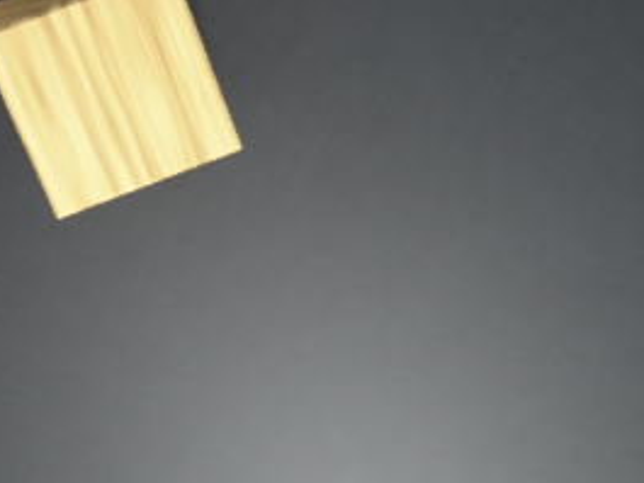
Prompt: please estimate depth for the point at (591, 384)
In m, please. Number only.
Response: 0.424

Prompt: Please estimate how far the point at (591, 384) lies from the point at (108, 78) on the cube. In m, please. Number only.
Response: 0.209

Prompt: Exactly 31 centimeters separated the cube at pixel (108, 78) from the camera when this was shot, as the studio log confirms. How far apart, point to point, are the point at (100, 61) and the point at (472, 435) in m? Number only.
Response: 0.196

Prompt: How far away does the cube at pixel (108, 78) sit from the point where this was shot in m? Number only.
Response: 0.31

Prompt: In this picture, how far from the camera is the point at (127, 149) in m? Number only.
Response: 0.317

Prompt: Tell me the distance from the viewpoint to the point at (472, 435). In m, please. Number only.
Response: 0.427

